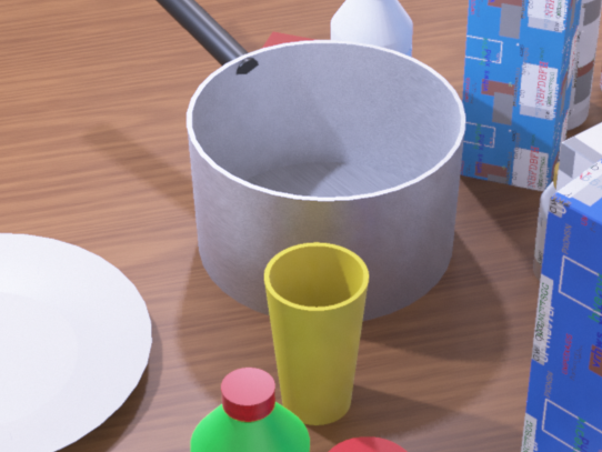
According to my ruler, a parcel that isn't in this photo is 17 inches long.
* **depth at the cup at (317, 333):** 41.3 inches
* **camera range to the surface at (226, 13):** 59.9 inches
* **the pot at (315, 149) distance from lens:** 52.3 inches
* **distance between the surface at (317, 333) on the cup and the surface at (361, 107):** 11.8 inches
